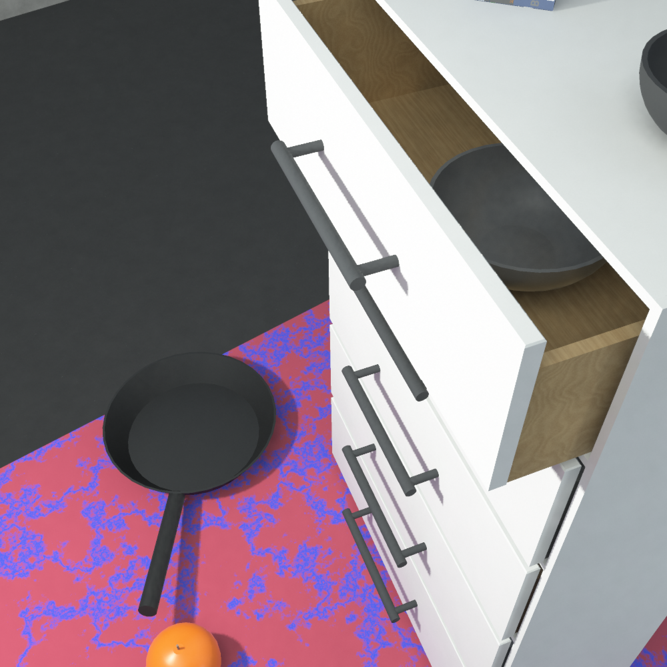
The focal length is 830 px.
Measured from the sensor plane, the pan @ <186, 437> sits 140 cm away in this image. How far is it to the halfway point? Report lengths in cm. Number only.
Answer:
70
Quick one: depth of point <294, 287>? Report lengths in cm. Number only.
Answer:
271
